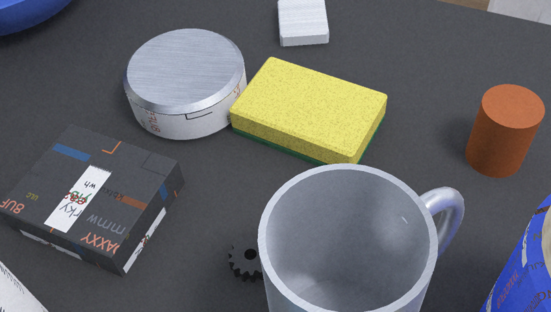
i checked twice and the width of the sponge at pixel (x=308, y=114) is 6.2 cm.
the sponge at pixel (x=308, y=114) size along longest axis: 9.3 cm
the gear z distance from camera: 32.4 cm
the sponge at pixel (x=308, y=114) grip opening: 6.2 cm
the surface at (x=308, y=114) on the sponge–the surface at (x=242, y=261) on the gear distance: 10.7 cm
